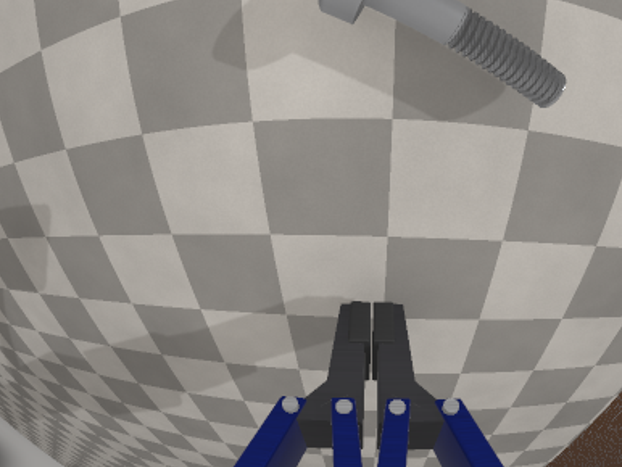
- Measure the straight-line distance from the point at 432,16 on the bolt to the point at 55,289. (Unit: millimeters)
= 221
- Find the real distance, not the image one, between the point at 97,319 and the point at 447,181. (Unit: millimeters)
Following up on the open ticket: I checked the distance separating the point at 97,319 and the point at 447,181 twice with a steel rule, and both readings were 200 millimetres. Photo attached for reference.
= 200
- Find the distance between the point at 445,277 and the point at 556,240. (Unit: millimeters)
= 46
